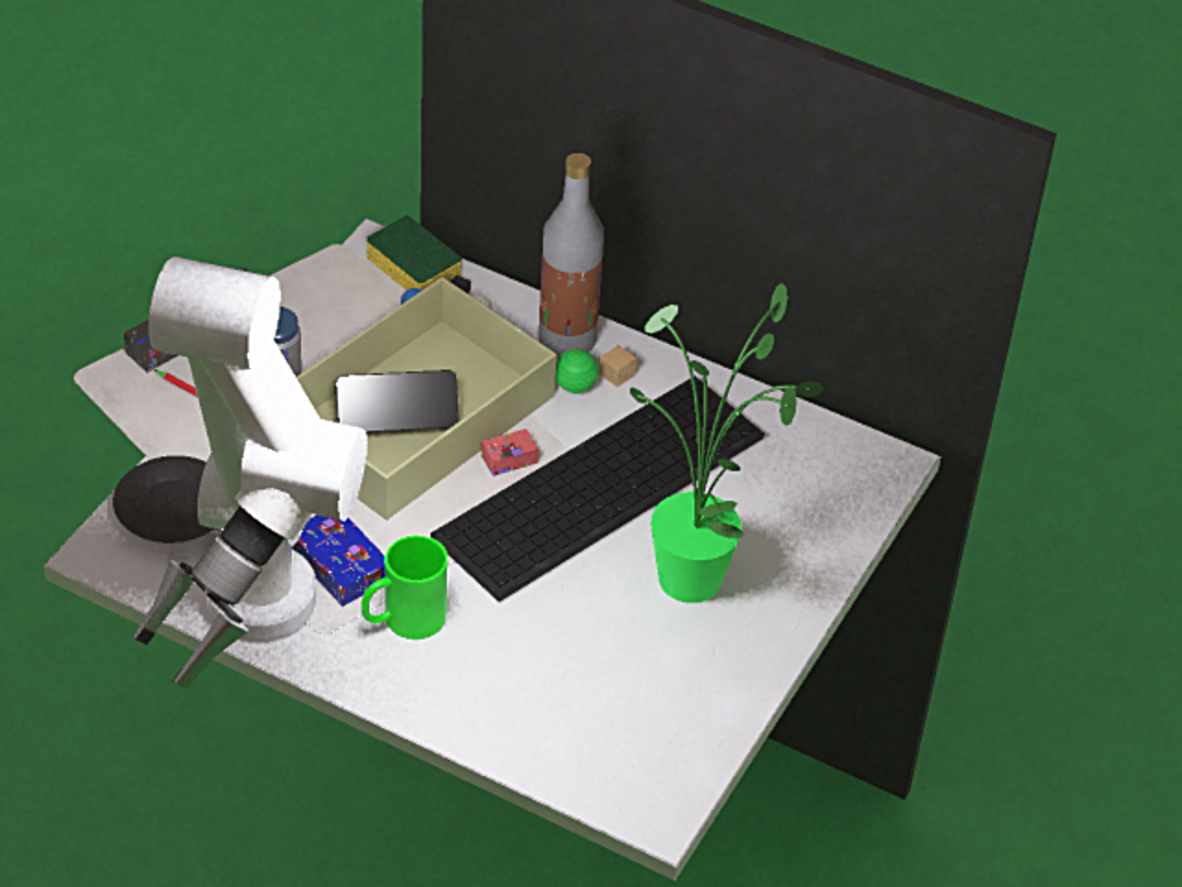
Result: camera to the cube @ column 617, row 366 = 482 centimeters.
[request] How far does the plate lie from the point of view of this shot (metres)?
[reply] 4.6
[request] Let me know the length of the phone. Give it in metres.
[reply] 0.2
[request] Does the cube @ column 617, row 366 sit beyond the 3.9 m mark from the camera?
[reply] Yep.
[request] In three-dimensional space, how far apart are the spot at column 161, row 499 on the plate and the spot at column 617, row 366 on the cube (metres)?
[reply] 0.82
